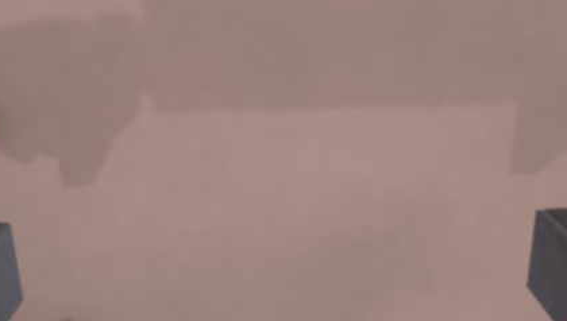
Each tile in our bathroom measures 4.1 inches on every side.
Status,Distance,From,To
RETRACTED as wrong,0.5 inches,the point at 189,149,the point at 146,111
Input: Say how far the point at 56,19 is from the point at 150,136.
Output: 1.5 inches.
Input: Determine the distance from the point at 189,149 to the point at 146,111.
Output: 0.6 inches.
